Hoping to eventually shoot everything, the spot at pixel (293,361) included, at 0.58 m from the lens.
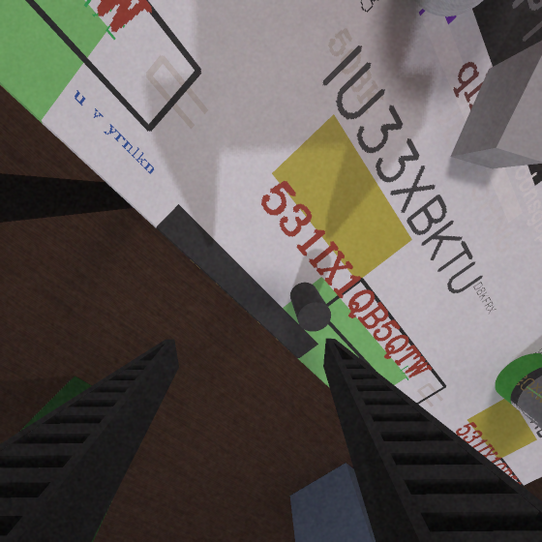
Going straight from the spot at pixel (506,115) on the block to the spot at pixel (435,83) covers 0.04 m.
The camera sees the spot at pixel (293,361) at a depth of 1.31 m.
